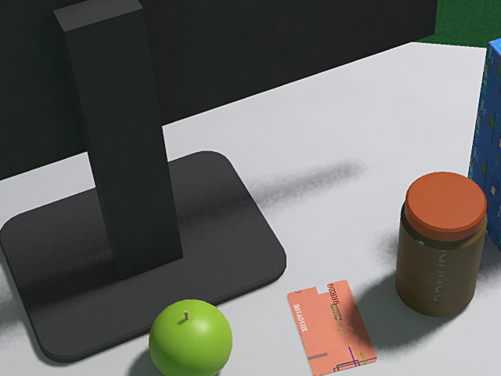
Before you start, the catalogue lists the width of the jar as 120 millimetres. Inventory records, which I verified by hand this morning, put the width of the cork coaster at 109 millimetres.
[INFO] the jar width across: 120 millimetres.
